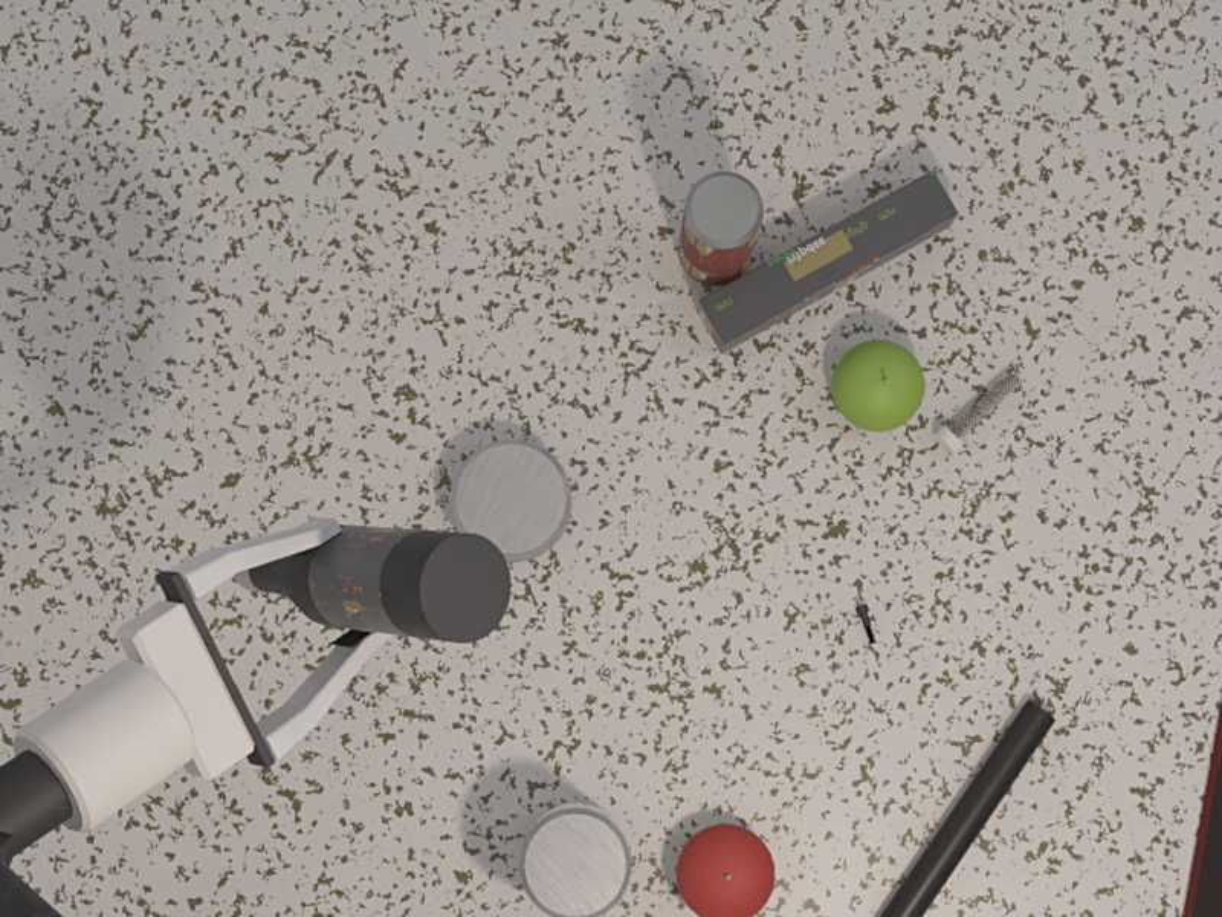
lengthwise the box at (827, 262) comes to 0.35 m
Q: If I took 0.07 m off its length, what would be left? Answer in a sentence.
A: Going by the figure you gave, it's 0.28 m.
